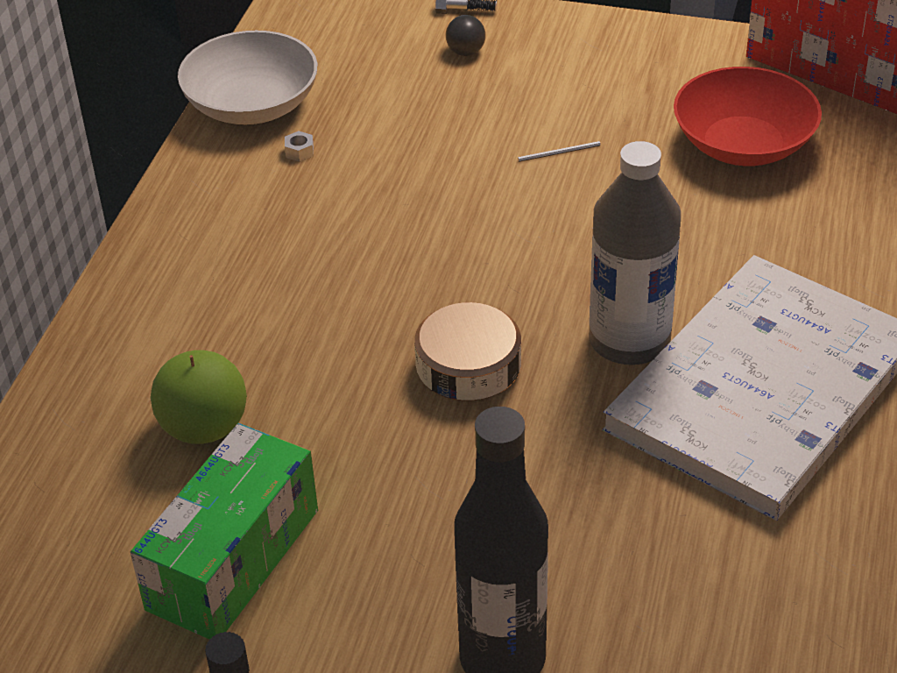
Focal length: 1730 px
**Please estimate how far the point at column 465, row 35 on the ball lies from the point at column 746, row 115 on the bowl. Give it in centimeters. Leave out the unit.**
28.4

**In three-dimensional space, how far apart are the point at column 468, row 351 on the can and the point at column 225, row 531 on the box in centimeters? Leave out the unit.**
26.8

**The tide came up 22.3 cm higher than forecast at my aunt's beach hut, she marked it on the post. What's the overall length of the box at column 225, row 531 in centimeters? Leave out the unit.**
15.3

